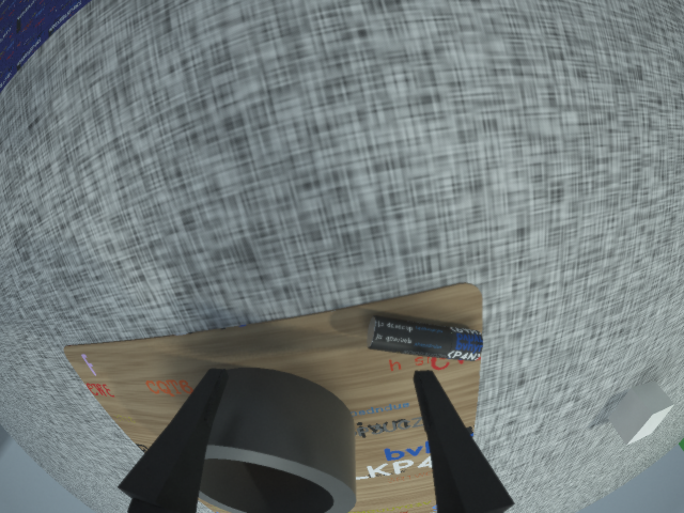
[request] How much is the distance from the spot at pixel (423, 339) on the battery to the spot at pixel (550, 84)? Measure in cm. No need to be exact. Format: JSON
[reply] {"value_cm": 12}
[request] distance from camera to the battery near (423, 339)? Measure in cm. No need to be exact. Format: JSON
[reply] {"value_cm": 12}
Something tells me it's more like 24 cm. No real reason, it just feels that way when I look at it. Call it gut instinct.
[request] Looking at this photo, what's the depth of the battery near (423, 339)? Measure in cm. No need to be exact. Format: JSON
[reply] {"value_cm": 12}
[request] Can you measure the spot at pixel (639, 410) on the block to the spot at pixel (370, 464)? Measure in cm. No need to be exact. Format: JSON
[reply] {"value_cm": 24}
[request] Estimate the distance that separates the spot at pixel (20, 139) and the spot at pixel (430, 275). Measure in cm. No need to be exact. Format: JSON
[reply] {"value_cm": 23}
